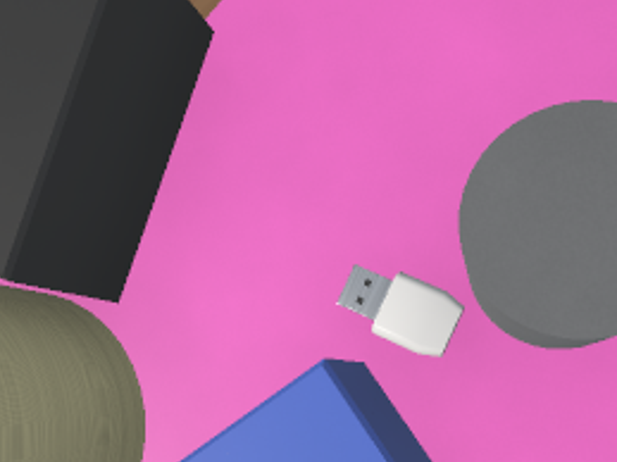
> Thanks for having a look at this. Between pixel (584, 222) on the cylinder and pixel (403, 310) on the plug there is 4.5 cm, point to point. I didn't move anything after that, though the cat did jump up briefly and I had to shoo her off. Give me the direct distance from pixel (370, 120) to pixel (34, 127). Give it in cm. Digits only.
6.8
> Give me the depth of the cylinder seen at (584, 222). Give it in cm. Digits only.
10.4
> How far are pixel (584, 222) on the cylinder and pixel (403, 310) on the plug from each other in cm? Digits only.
4.5
